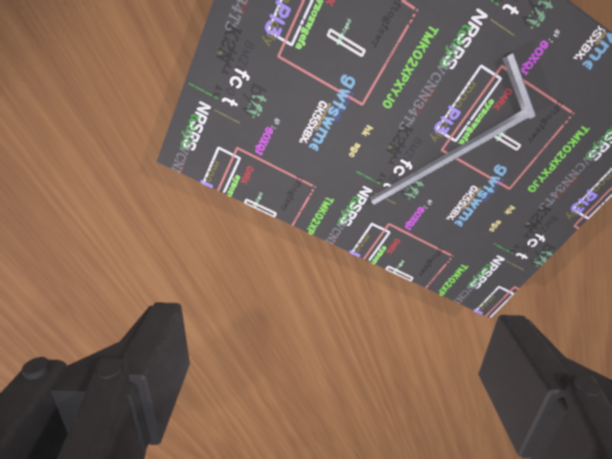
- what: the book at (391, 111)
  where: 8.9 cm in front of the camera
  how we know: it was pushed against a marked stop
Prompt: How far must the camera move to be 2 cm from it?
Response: 6.9 cm

